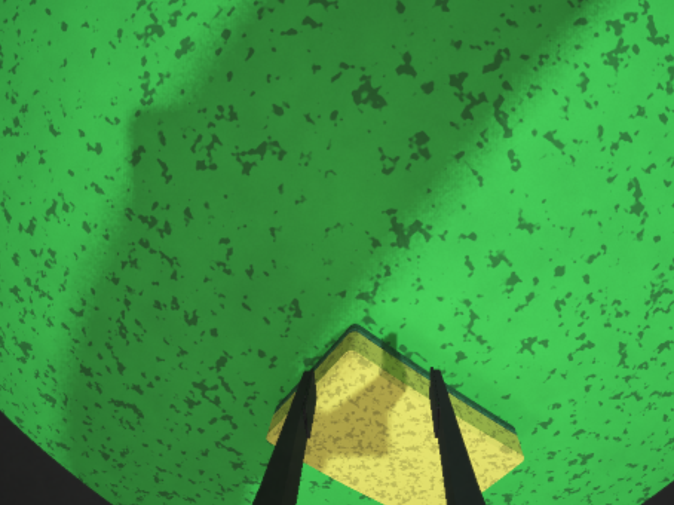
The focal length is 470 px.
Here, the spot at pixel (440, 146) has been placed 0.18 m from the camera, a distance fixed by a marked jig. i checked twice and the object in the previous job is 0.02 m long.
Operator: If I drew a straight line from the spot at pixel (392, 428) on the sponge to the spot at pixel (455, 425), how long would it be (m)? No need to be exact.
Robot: Straight line: 0.07 m.
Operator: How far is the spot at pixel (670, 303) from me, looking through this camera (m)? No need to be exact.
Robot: 0.19 m from the camera.
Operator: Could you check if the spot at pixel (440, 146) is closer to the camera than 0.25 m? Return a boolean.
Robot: True
